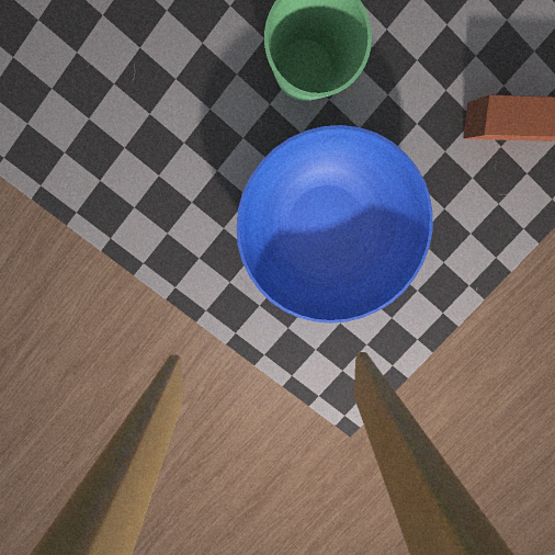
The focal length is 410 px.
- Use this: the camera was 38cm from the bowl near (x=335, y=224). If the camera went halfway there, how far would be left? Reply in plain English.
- Going by the figure you gave, it's 19cm.
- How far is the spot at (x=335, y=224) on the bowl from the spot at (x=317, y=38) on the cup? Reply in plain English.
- I get 15.7cm.
